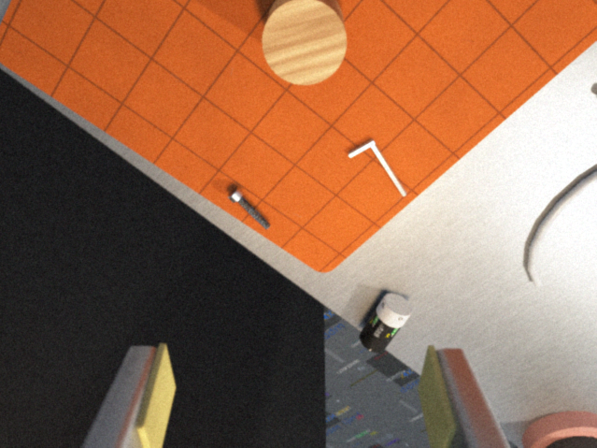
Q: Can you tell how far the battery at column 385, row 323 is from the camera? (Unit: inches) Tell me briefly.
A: 16.8 in from the camera.
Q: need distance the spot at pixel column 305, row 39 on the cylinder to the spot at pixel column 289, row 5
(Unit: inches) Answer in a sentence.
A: It's about 0.8 in.
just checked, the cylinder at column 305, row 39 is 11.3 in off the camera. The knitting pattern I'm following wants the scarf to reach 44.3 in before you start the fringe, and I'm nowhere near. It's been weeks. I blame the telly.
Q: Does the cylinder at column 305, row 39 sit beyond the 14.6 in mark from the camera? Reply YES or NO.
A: NO
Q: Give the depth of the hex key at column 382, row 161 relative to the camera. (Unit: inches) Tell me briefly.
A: Depth: 14.5 in.
